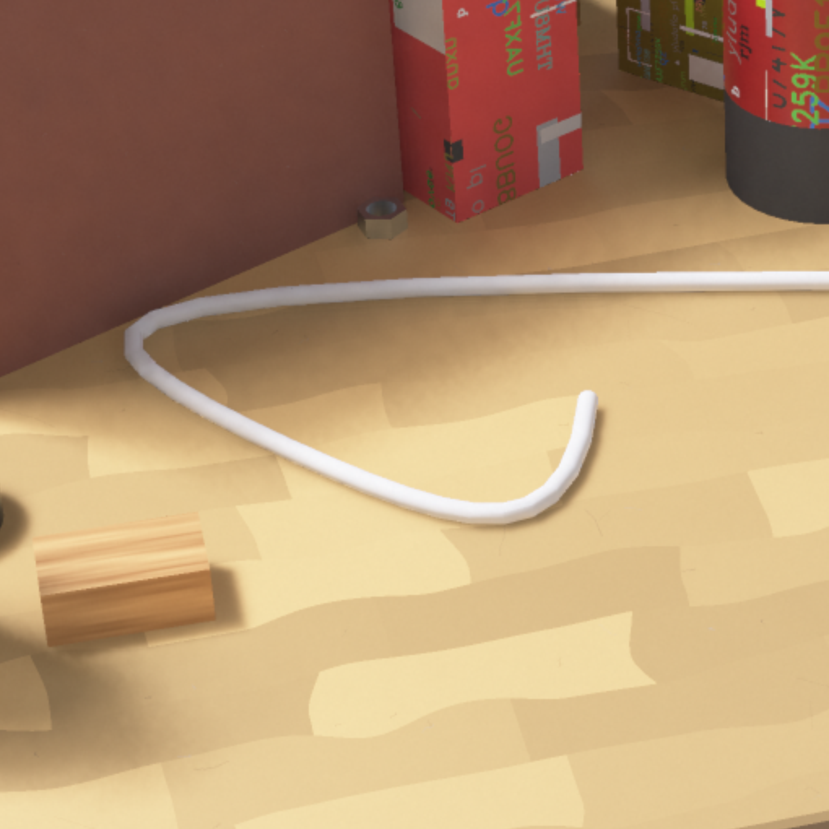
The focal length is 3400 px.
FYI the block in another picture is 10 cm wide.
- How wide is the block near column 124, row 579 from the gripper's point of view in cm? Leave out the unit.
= 3.6
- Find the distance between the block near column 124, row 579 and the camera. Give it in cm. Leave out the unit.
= 103.4
